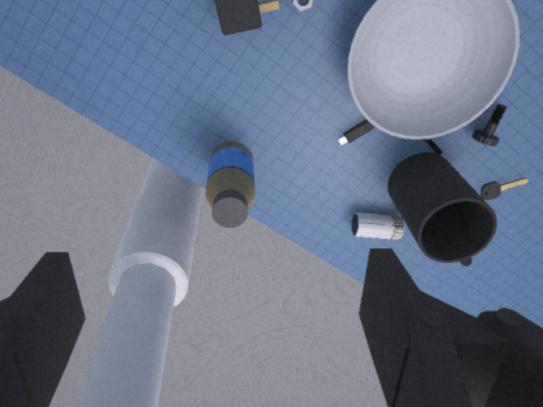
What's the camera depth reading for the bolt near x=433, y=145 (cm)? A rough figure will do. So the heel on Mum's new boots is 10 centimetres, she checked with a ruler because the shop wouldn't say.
44
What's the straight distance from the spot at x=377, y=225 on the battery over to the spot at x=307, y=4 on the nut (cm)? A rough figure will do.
23
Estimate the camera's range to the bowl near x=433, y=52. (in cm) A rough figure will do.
40
